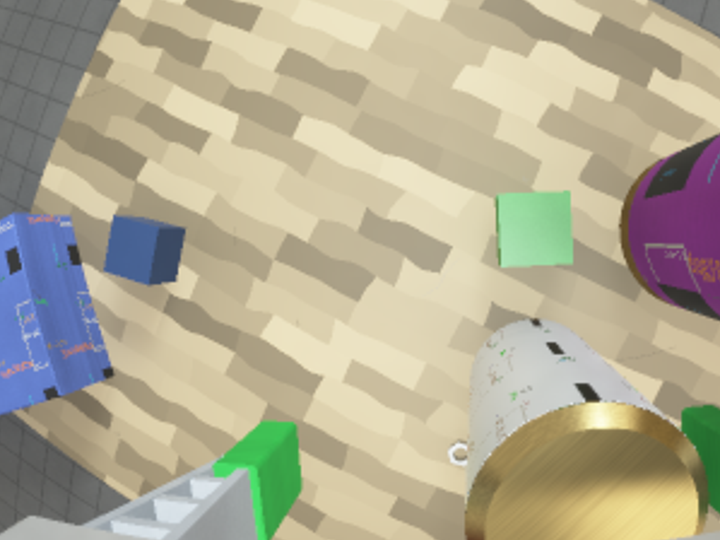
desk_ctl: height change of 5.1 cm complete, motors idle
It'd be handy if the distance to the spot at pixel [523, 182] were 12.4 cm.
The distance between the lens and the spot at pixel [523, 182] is 23 cm.
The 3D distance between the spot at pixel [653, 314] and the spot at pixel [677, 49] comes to 11.8 cm.
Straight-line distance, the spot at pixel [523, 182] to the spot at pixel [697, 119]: 8.3 cm.
